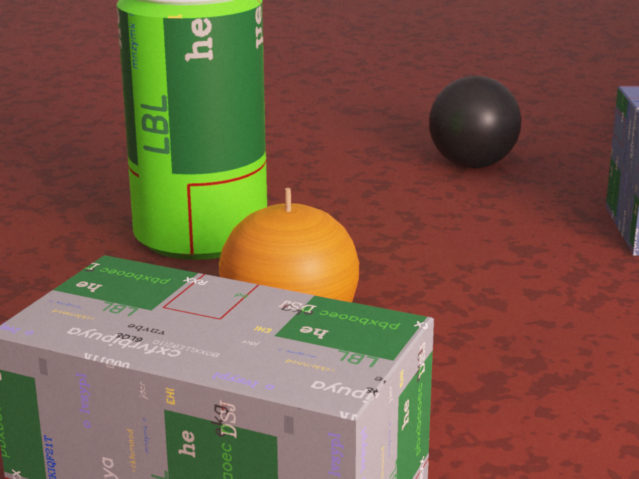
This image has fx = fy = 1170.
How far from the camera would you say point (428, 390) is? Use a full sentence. Point (428, 390) has a depth from the camera of 389 mm.
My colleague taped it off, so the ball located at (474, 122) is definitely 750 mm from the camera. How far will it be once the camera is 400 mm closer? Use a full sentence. Going by the figure you gave, it's 350 mm.
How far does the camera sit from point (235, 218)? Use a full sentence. The distance between the lens and point (235, 218) is 644 mm.
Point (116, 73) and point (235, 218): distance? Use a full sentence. Measured in 3D, the distance from point (116, 73) to point (235, 218) is 410 mm.
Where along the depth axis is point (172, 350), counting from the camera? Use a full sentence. The camera is separated from point (172, 350) by 388 mm.
